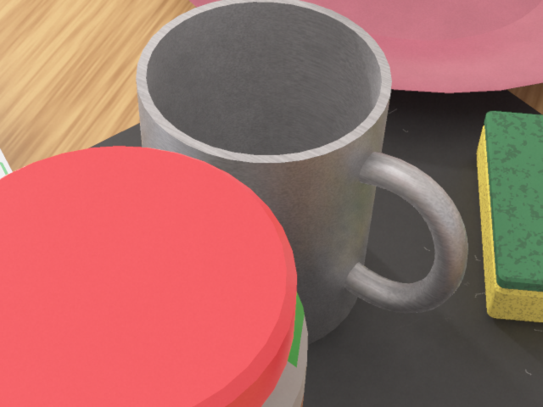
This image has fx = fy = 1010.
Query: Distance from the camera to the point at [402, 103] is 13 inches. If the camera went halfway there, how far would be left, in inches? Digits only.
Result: 6.5
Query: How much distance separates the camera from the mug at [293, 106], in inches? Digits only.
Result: 10.7
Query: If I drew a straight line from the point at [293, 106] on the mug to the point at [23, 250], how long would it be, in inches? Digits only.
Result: 5.6
